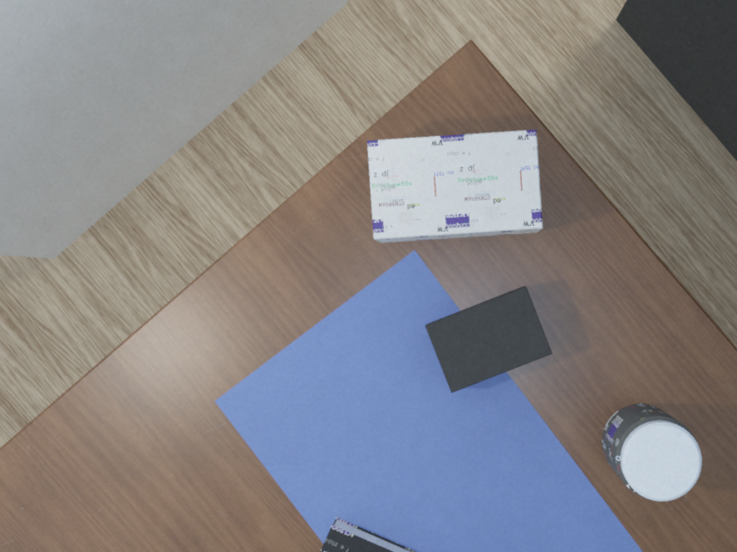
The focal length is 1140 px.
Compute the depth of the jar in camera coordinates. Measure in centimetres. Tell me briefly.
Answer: 80.4 centimeters from the camera.
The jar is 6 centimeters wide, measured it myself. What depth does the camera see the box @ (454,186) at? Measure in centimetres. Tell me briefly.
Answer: Depth: 86.9 centimeters.
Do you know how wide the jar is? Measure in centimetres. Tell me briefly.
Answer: 6 centimeters wide.
